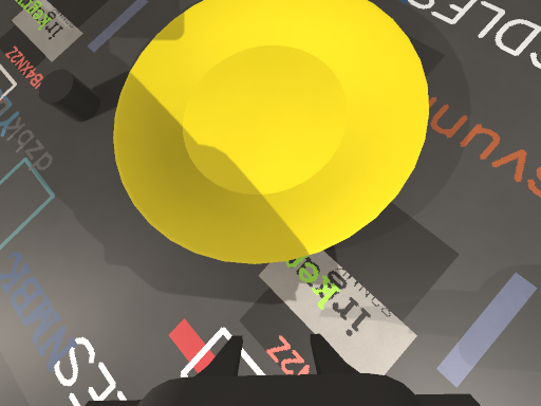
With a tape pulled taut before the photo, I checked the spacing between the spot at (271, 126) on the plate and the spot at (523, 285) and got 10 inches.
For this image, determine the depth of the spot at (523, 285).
8 inches.
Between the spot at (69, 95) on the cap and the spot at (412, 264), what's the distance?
15 inches.
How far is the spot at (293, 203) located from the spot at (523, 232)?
8 inches.
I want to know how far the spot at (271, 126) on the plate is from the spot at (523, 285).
10 inches.
